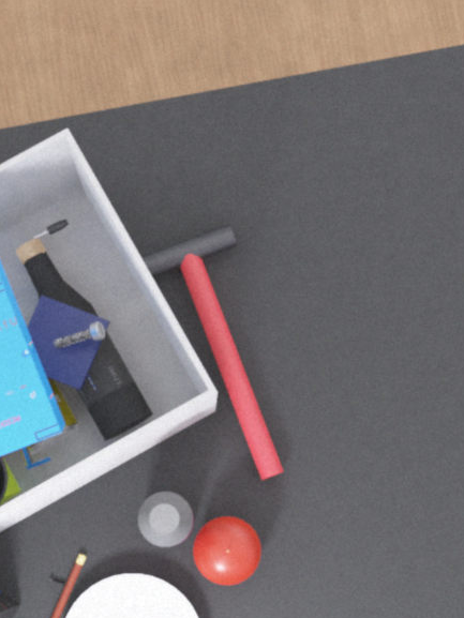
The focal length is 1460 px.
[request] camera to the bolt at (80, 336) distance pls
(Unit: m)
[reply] 1.54m.
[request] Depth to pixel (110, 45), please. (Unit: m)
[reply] 2.6m.
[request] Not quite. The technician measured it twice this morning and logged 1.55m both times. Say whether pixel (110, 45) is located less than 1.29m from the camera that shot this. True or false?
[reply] False.
